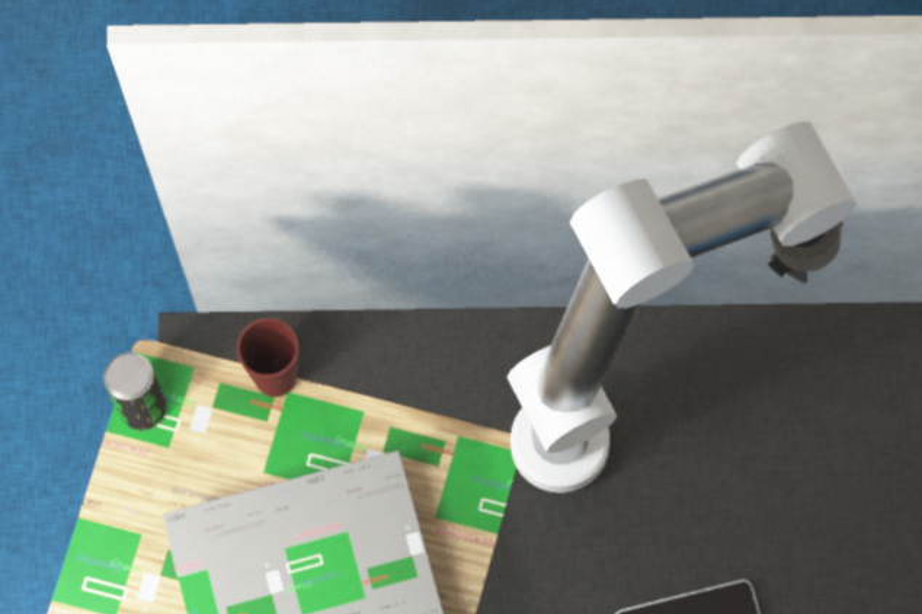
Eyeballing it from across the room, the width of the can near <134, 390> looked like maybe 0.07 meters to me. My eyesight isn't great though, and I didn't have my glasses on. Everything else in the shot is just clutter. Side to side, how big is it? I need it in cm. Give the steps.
Depth ≈ 329.5 cm
Endpoints: (112, 401), (157, 381)
Apparent size = sqrt((157 - 112)^2 + (401 - 381)^2) = 49 px
Focal length ≈ 3090 px
Physical size = depth * apparent size / focal length = 329.5 * 49 / 3090 = 5.2 cm
